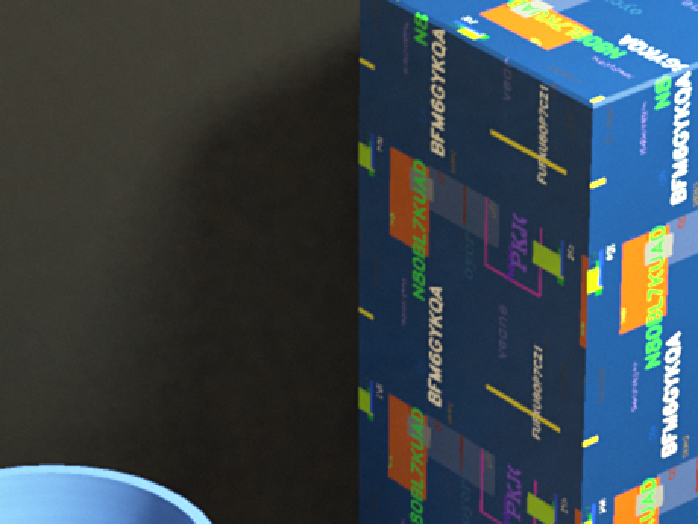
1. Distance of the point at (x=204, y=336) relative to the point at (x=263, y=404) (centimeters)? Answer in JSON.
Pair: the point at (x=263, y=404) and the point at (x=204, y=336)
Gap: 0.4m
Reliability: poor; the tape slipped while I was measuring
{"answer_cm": 2.3}
